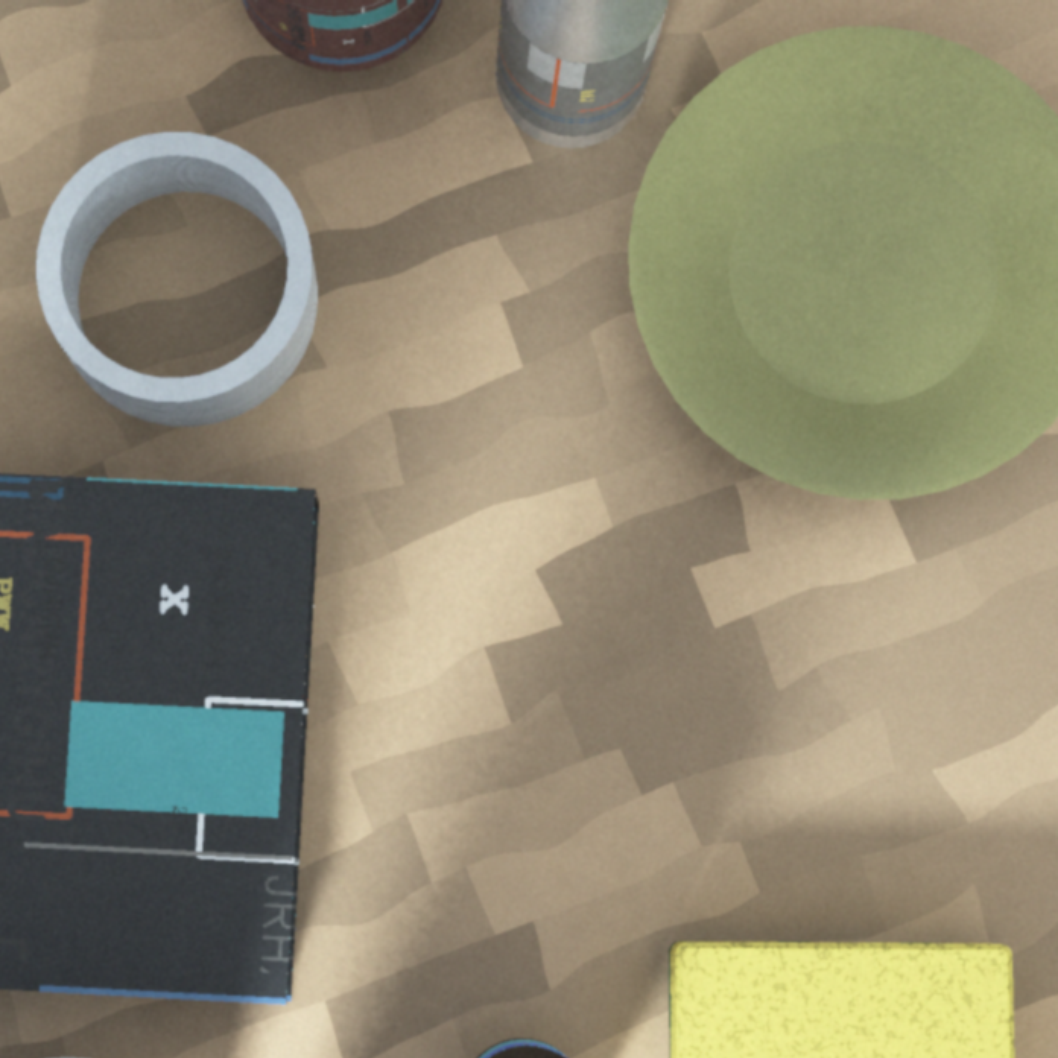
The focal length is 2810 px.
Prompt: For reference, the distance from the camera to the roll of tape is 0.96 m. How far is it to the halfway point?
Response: 0.48 m

